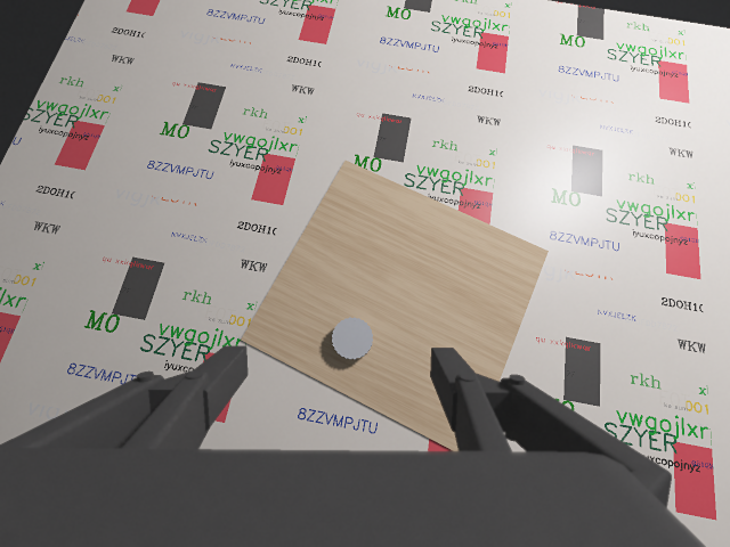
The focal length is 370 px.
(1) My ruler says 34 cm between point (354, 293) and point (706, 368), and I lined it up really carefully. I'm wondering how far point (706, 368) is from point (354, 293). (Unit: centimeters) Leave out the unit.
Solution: 34
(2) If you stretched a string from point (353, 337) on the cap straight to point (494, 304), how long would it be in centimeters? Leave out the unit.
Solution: 14.1
